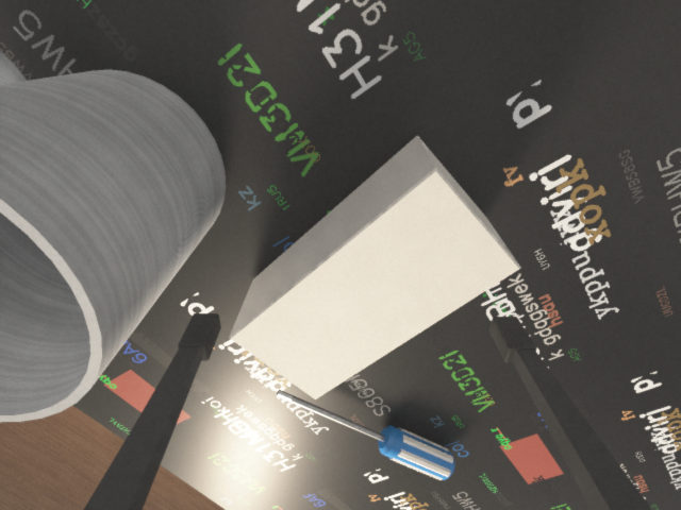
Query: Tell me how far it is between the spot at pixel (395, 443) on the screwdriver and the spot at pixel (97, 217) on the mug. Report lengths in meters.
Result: approximately 0.238 metres
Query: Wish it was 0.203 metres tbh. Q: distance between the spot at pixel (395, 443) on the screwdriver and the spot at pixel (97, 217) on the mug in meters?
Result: approximately 0.238 metres
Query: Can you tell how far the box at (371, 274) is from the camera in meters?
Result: approximately 0.159 metres
